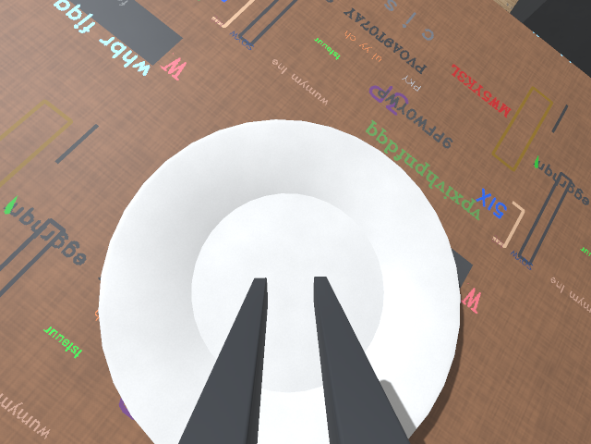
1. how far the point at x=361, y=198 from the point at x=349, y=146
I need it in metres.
around 0.033 m
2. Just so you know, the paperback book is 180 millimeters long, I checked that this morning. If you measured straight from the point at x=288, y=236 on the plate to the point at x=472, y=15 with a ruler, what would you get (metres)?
around 0.235 m
